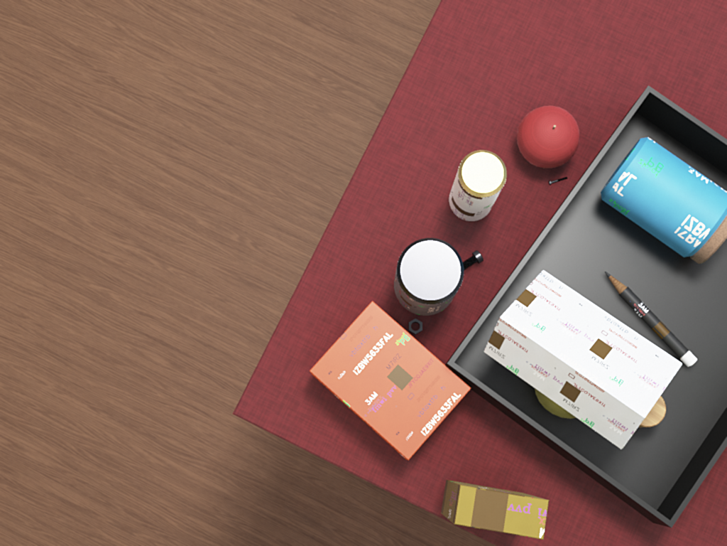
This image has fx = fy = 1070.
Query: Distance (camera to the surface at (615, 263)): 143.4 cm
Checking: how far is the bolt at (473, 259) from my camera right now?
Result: Depth: 142.5 cm.
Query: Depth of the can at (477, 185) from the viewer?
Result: The depth is 130.1 cm.
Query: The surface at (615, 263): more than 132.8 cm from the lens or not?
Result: Yes.
